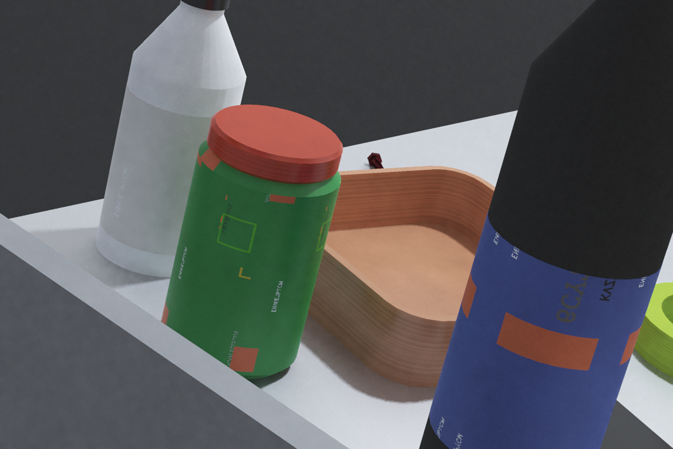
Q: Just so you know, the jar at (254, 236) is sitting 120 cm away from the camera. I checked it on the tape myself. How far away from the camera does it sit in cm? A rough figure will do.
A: 120 cm
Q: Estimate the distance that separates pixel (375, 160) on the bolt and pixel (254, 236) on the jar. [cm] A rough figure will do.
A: around 46 cm
